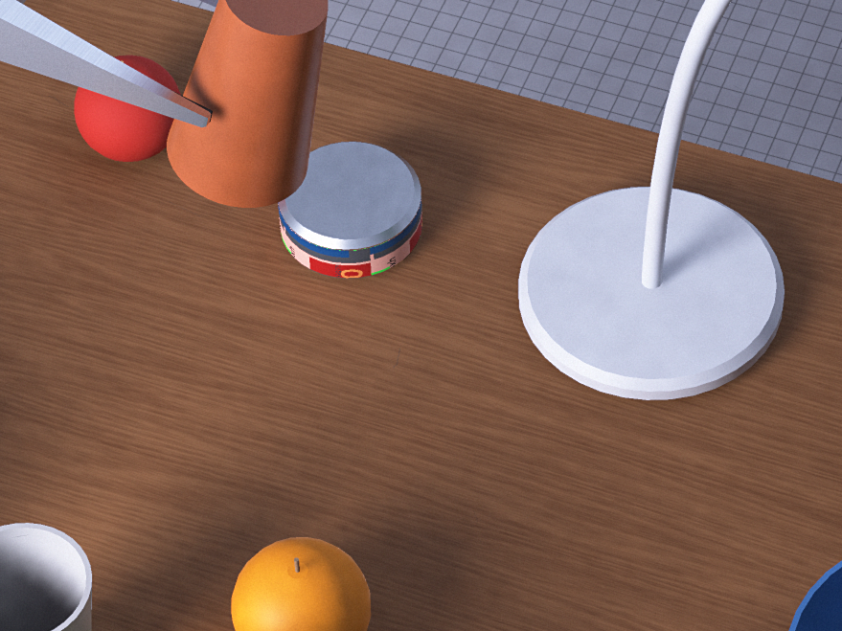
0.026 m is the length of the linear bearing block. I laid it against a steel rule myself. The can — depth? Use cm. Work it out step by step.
Actual size ≈ 8.4 cm
Edge pixels: (279, 210), (421, 210)
Apparent size = 421 - 279 = 142 px
Focal length ≈ 3080 px
Depth = focal length · actual size / apparent size = 3080 · 8.4 / 142 = 182.2 cm
